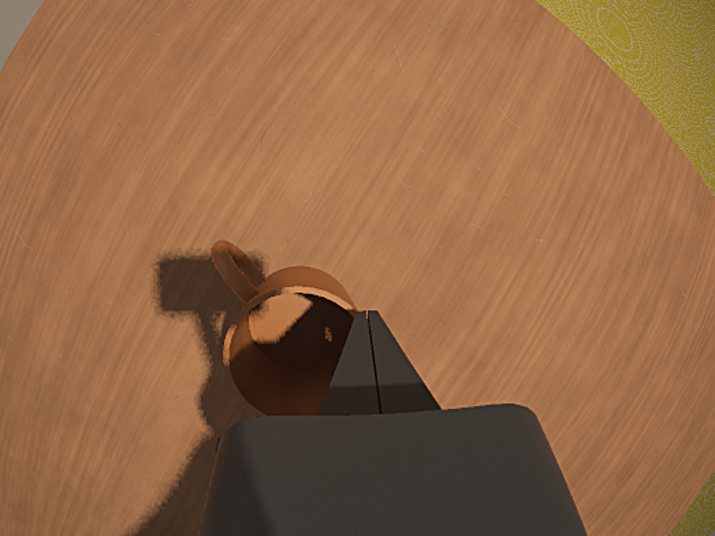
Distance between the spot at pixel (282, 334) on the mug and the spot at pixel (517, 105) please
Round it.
About 0.25 metres, straight-line.

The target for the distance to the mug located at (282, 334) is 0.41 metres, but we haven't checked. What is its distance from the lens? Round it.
I'd say 0.27 metres.

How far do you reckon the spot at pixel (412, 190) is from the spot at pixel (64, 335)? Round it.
About 0.29 metres.

